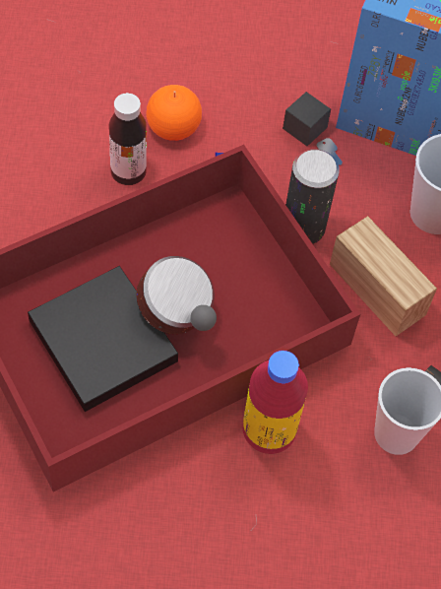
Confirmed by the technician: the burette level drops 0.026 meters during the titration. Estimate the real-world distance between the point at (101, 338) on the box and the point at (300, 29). 0.55 meters
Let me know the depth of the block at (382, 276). 1.42 meters
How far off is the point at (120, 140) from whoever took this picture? 1.46 meters
